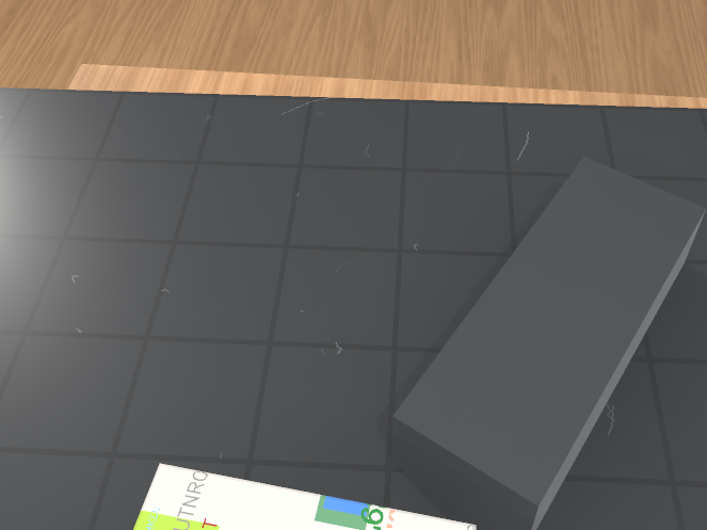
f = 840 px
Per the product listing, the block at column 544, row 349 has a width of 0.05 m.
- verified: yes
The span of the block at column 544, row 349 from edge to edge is 0.05 m.
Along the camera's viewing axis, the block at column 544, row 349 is 0.27 m out.
